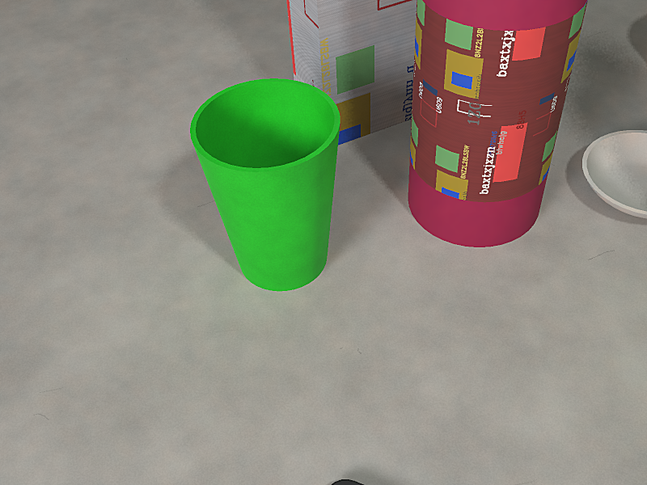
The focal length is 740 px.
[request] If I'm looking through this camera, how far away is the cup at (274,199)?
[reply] 384 millimeters.
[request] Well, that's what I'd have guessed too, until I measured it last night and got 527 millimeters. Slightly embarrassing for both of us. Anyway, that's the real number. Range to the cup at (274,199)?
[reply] 527 millimeters.
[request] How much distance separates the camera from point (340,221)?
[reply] 677 millimeters.
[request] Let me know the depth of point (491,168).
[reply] 579 millimeters.
